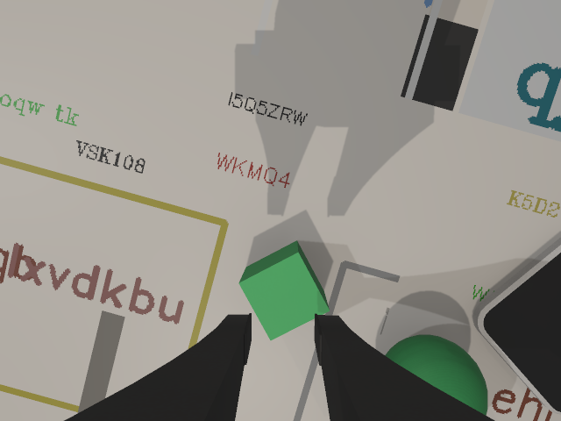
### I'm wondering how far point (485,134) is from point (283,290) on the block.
121 mm.

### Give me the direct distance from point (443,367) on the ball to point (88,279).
171 mm.

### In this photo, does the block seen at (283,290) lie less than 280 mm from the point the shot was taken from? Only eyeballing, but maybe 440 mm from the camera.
Yes.

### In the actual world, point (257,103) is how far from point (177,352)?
132 mm.

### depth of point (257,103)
191 mm.

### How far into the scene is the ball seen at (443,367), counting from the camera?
162 mm.

